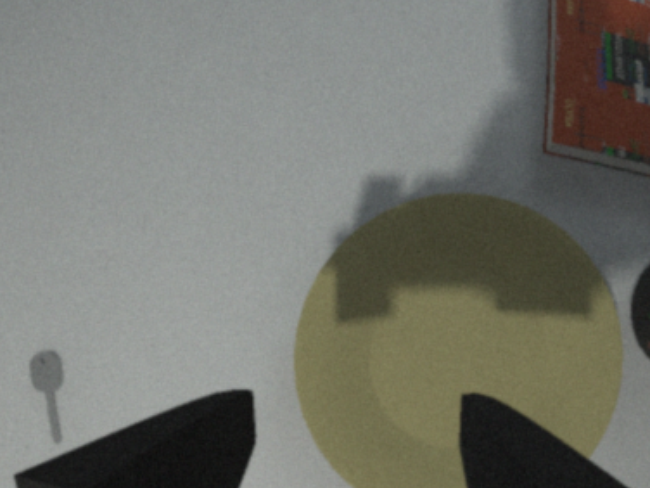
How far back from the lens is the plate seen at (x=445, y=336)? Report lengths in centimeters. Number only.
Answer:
27.5
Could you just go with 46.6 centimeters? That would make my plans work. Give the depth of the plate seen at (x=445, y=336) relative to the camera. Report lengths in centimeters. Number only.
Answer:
27.5
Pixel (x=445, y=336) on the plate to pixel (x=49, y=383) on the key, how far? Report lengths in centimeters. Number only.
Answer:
23.9
